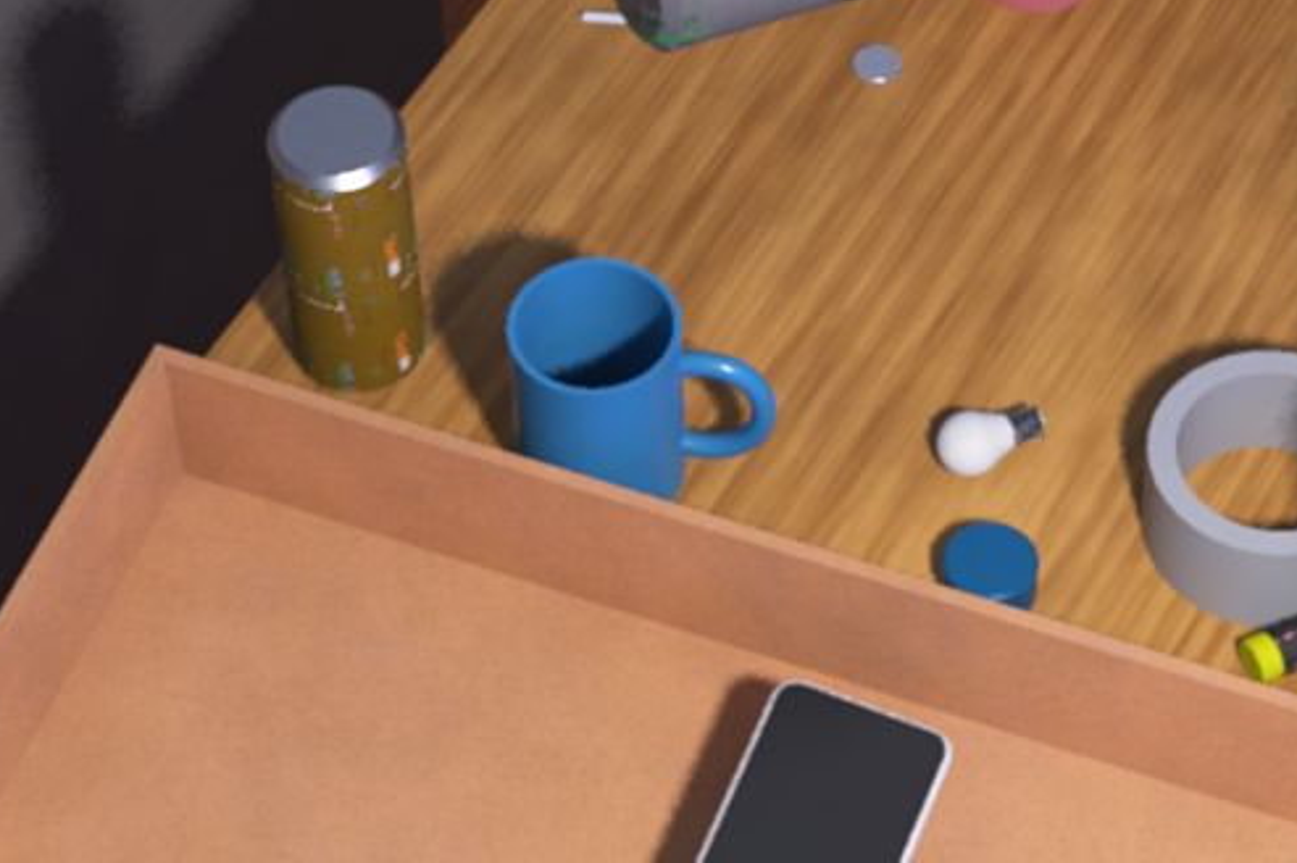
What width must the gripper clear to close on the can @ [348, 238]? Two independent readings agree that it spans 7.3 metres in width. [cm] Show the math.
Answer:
7.3 metres can't be right, so I'll go by the picture.
Depth ≈ 187.6 cm
Edges: (282, 247), (413, 231)
Apparent size = √((413 − 282)² + (247 − 231)²) = 132 px
Focal length ≈ 4850 px
Real size = depth × apparent size ÷ focal length = 187.6 × 132 ÷ 4850 = 5.1 cm
